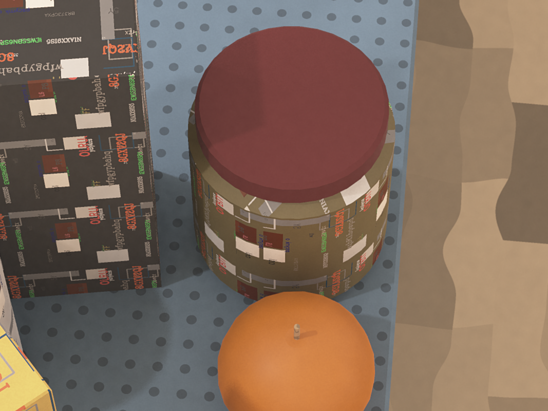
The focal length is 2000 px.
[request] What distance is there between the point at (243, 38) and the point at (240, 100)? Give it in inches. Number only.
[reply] 1.3
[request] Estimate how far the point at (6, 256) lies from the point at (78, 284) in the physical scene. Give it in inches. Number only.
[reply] 1.7
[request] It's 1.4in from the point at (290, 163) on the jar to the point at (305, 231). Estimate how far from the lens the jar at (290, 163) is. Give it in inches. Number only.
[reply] 33
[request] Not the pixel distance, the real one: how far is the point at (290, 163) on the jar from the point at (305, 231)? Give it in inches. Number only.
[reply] 1.4
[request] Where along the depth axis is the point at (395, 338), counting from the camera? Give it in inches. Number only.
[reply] 71.2
